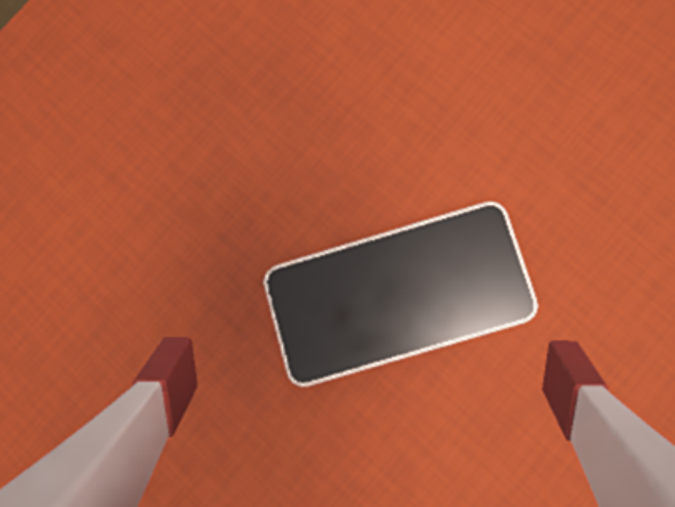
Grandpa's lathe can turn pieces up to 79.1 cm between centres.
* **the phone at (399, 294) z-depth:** 29.2 cm
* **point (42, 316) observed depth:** 32.8 cm
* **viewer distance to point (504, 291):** 28.4 cm
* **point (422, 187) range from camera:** 30.3 cm
